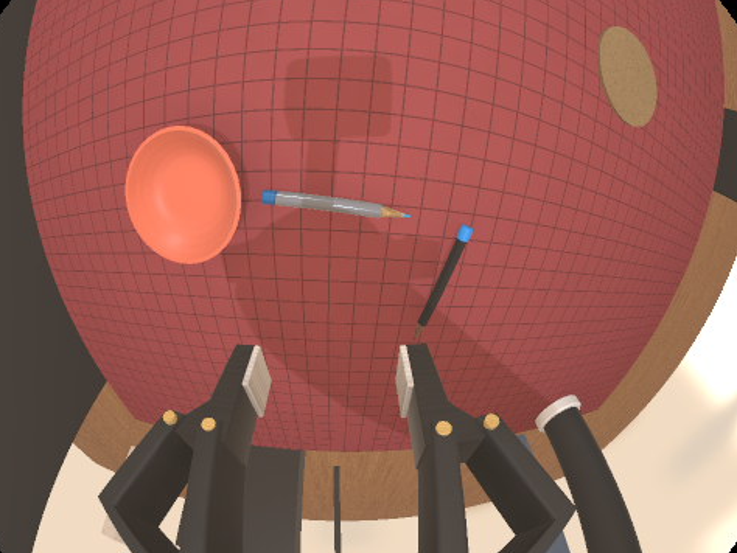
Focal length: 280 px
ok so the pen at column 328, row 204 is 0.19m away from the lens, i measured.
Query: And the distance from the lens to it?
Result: The camera is 0.19m from the pen at column 328, row 204.
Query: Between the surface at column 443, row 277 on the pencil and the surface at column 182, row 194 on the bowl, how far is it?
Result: I get 0.22m.
